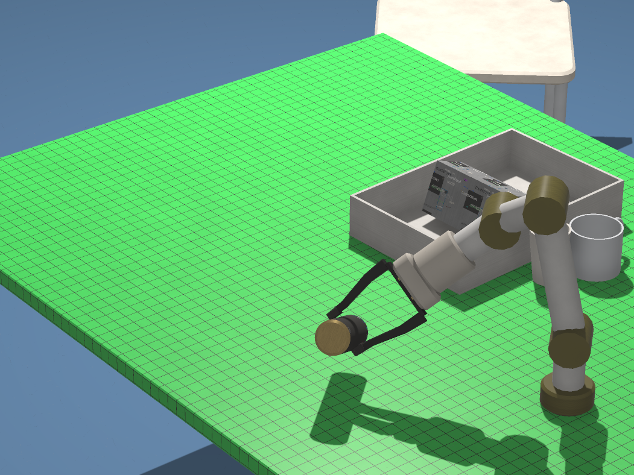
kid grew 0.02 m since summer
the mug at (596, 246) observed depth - 3.76 m.
